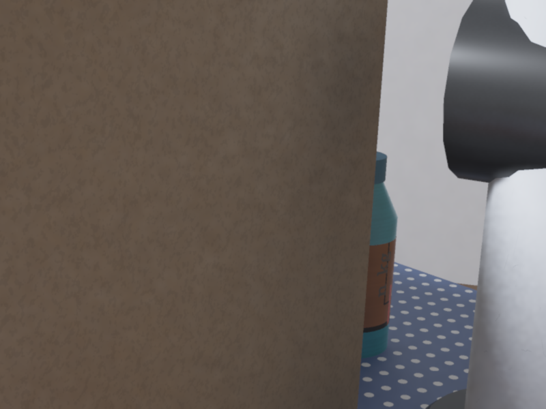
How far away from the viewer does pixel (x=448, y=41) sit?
Maybe 2.984 meters.
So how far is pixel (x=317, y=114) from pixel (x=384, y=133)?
About 2.73 meters.
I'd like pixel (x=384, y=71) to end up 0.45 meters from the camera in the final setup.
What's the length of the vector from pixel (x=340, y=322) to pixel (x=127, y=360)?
About 0.149 meters, straight-line.
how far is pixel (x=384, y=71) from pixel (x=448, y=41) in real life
0.209 meters or so.
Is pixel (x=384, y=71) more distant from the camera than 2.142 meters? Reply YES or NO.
YES.
